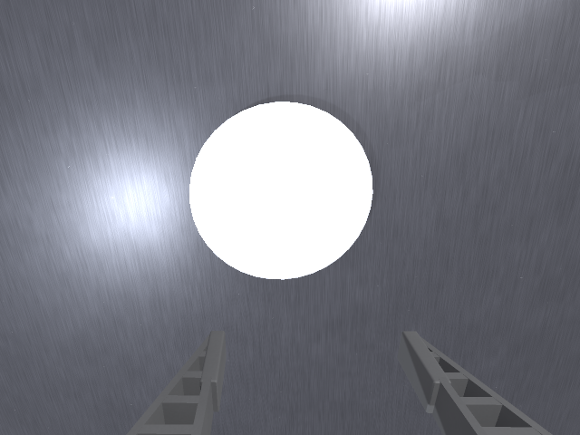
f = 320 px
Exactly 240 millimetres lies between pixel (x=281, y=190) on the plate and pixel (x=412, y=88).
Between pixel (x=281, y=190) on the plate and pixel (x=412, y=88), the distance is 240 millimetres.
